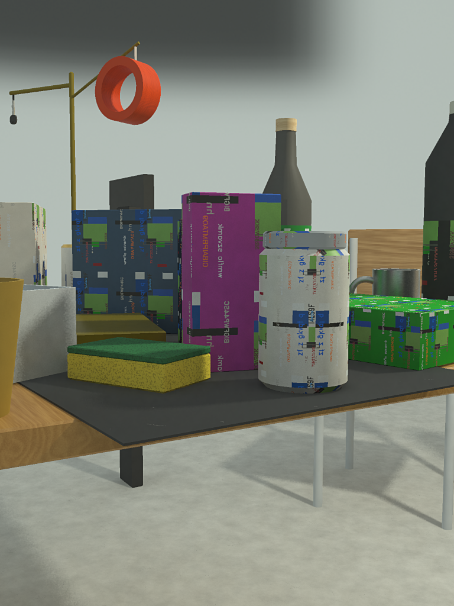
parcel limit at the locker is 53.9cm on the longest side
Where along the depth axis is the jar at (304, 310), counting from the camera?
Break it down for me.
Actual size ≈ 7.5 cm
Edge pixels: (259, 311), (348, 312)
Size in pixels = √((348 − 259)² + (312 − 311)²) = 89 px
Focal length ≈ 670 px
Depth = focal length × actual size ÷ size in pixels = 670 × 7.5 ÷ 89 = 56.5 cm
